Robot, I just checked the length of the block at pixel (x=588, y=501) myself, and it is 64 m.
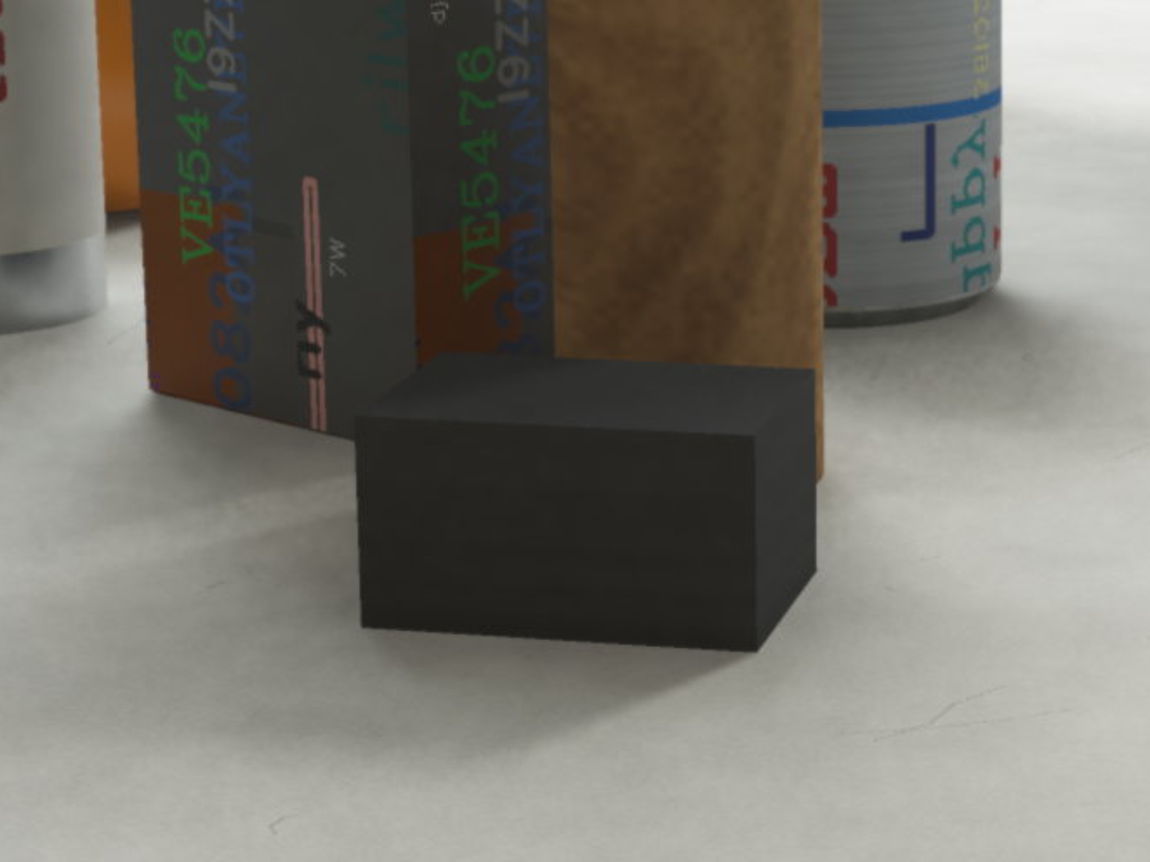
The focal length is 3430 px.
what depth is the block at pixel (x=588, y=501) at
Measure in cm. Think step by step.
64 m can't be right, so I'll go by the picture.
Real size ~ 6.4 cm
Endpoints: (357, 491), (815, 512)
Apparent size = sqrt((815 - 357)**2 + (512 - 491)**2) = 458 px
Distance = focal length * real size / apparent size = 3430 * 6.4 / 458 = 47.9 cm
